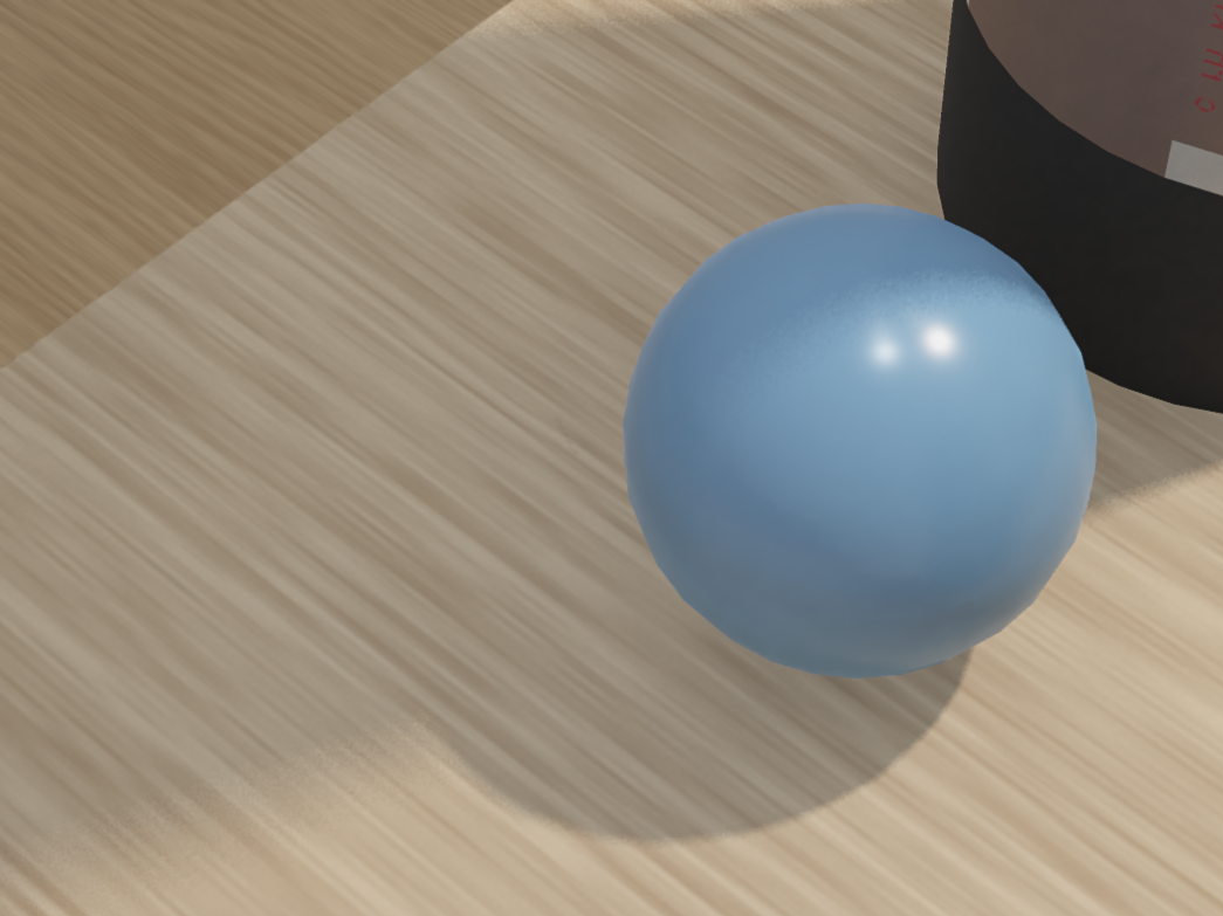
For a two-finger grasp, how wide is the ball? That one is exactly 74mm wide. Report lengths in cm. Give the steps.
True size: about 7.4 cm (your figure)
Answer: 7.4 cm
